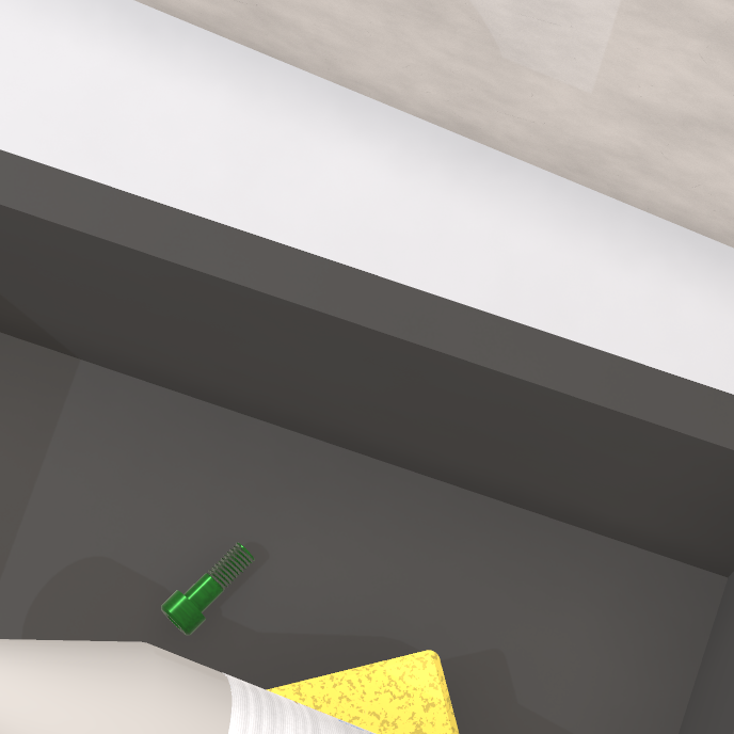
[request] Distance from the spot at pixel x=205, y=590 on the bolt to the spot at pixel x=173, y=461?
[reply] roughly 1.7 inches
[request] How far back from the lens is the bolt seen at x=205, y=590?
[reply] About 40.6 inches from the camera.
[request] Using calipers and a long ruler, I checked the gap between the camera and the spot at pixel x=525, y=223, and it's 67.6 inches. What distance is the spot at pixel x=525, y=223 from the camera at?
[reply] It's 67.6 inches, as stated.
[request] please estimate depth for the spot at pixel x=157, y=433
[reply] It's 38.5 inches away.
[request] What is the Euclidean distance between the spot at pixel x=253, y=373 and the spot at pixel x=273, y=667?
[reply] 3.6 inches
